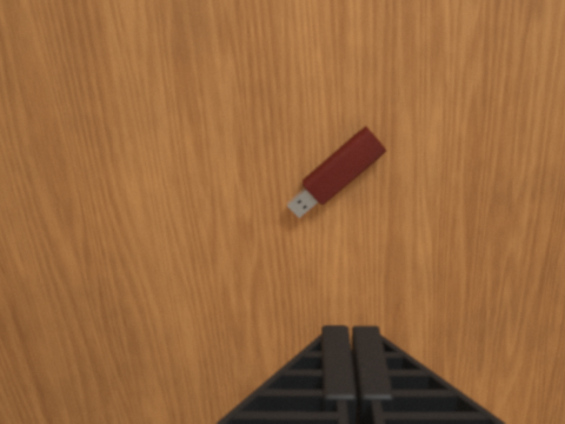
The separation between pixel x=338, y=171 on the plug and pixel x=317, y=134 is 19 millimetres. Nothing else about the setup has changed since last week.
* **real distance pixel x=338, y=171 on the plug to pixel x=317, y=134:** 19 millimetres.
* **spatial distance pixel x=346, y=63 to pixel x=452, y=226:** 90 millimetres.
